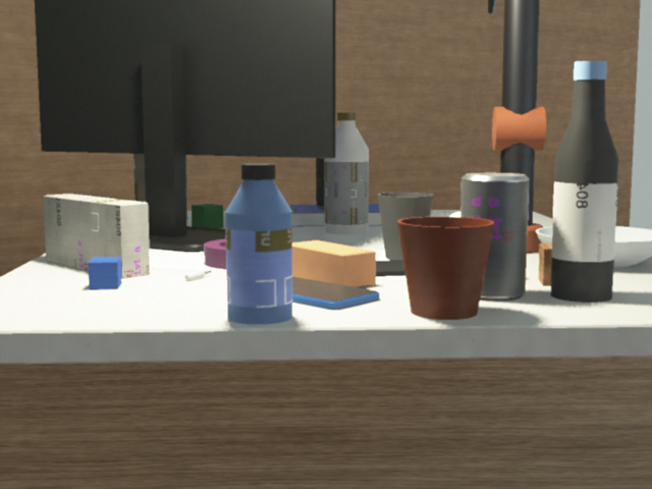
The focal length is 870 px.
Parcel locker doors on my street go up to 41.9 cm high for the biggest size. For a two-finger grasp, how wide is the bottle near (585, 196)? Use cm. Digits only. 5.9
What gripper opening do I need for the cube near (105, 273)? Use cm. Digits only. 3.2
